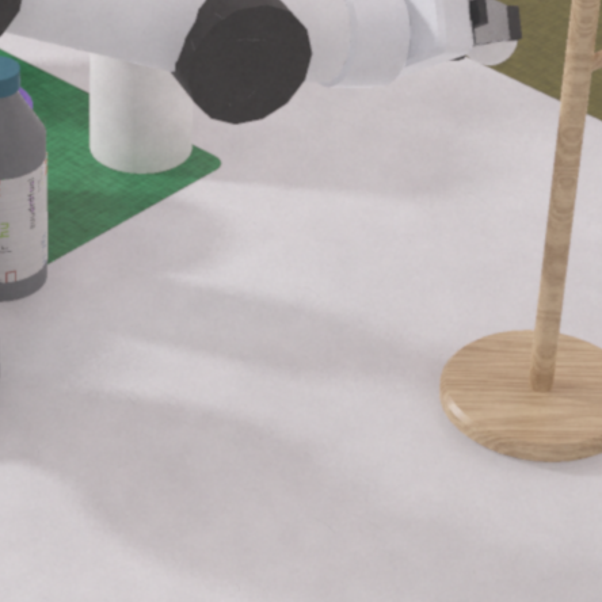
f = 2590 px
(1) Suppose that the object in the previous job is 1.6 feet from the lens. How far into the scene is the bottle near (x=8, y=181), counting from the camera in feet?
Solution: 5.2 feet.
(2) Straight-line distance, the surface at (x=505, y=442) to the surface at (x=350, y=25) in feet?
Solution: 0.9 feet.
